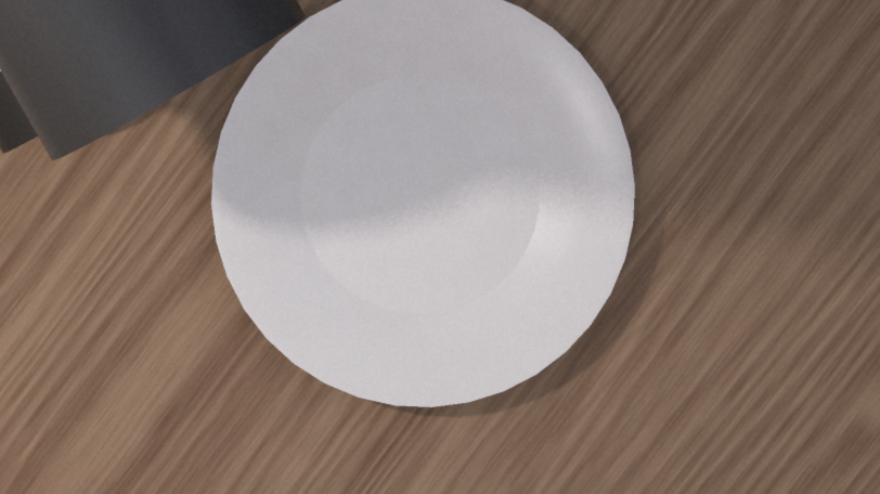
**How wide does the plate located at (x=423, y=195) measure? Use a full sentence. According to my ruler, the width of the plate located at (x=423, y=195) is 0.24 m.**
The width across the plate located at (x=423, y=195) works out to 0.24 m.

